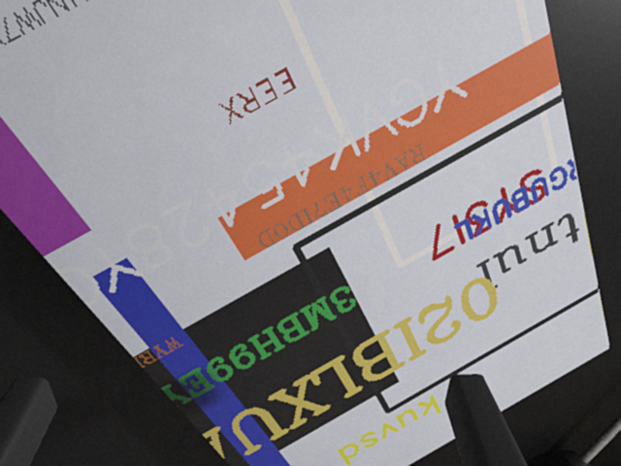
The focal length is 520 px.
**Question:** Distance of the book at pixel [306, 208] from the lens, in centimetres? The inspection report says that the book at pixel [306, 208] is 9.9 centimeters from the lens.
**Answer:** 9.9

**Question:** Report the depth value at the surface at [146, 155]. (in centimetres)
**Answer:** 8.7

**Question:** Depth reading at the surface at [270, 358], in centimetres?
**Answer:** 11.2

